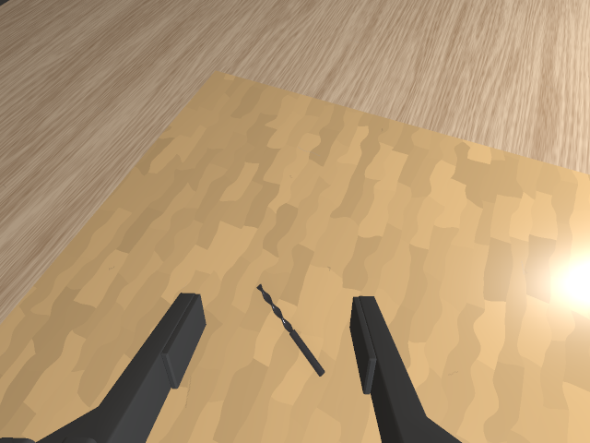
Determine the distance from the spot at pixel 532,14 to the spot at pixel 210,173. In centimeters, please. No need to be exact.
41
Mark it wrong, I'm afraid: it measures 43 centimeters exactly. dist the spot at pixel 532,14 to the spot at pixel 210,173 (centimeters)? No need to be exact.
43
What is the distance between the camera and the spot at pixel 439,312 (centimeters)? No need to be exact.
18
